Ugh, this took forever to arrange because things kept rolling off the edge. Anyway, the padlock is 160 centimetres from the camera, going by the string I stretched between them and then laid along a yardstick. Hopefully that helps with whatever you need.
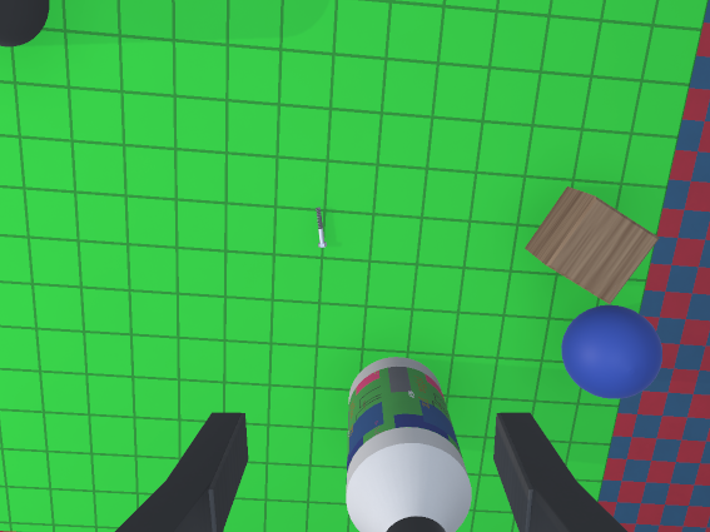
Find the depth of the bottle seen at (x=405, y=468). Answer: 26.8 centimetres
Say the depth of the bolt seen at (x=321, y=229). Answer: 35 centimetres
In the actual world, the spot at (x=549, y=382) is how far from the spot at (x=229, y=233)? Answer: 23.1 centimetres
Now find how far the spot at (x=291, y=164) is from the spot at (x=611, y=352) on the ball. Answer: 21.4 centimetres
